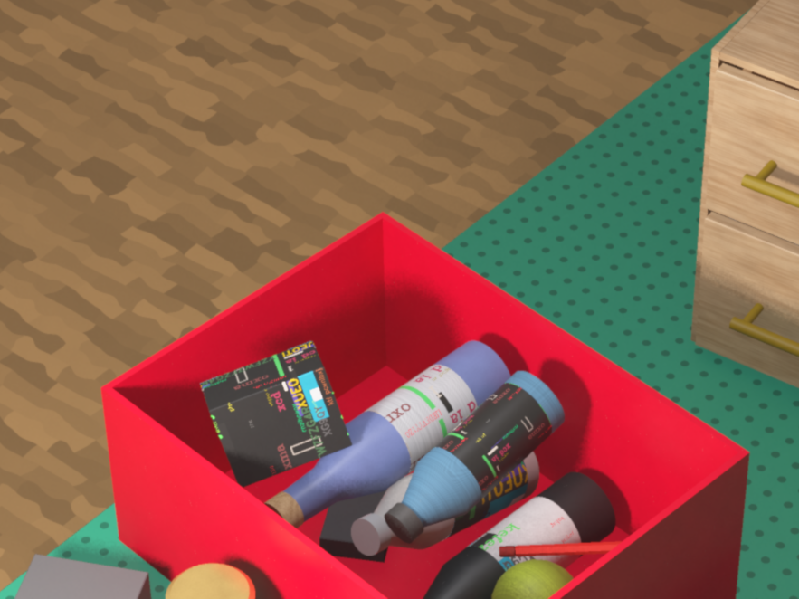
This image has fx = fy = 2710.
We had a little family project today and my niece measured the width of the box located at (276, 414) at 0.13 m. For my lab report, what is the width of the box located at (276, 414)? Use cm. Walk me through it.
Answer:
True size = 13.0 cm, as given
No estimate is needed, so the answer is 13.0 cm.
